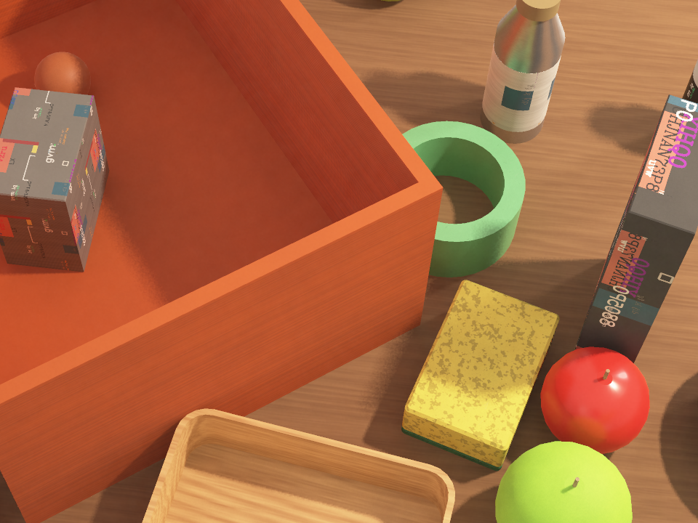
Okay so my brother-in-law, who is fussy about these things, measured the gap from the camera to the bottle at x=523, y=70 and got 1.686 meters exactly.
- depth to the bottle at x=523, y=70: 1.686 meters
